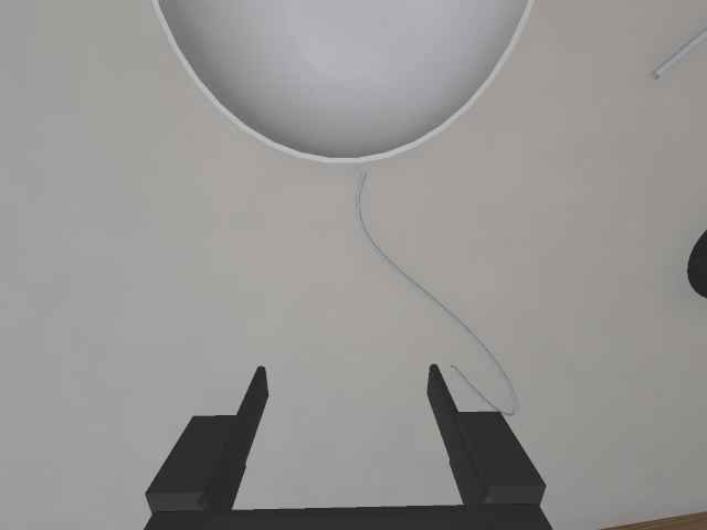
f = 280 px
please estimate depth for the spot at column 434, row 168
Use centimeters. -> 22.5 cm
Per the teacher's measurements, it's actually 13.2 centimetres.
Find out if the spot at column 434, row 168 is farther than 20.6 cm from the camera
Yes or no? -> No
